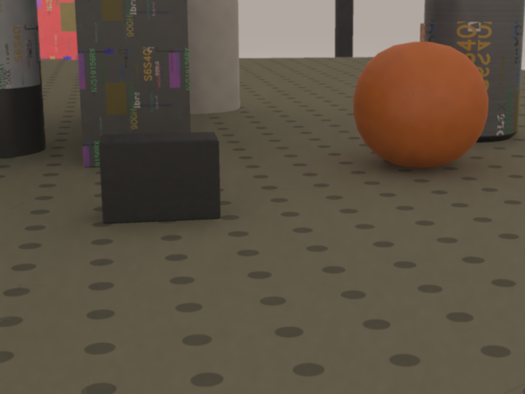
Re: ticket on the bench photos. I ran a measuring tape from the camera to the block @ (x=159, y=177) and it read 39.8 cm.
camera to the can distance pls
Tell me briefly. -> The camera is 59.4 cm from the can.
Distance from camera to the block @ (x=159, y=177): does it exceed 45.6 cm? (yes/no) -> no
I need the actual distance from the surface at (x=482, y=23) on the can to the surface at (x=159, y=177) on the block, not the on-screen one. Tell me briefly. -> Straight line: 28.4 cm.
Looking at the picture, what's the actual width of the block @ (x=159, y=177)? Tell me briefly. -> 5.2 cm
